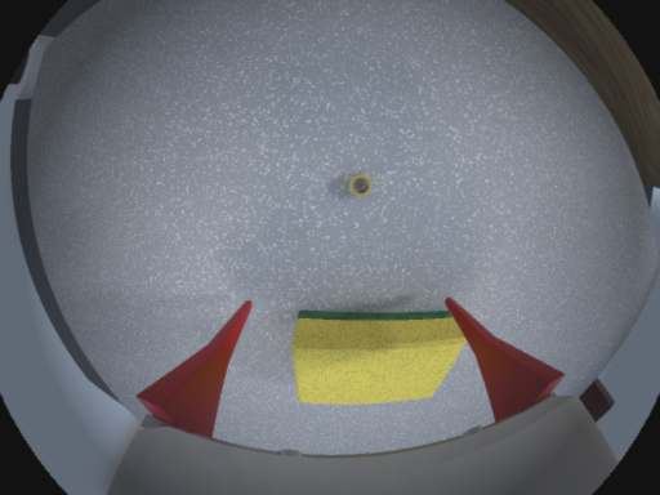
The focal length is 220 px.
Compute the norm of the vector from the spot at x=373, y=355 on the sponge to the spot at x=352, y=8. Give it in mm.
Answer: 168 millimeters
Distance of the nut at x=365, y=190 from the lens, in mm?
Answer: 94 millimeters
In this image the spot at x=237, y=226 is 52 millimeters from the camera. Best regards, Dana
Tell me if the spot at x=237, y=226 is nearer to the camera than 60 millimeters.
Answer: Yes
